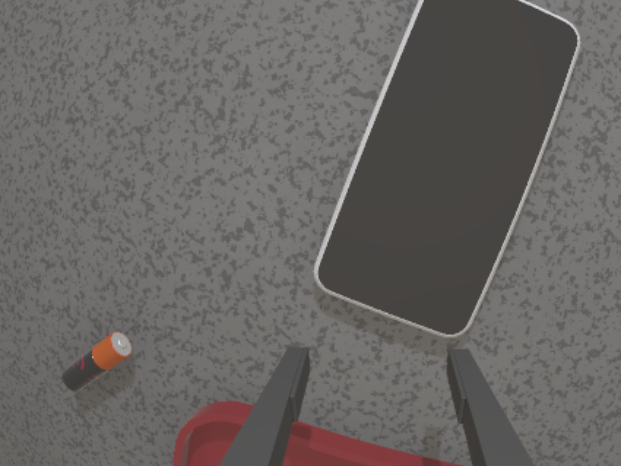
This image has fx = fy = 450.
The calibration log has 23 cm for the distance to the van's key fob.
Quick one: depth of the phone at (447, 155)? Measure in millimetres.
166 mm
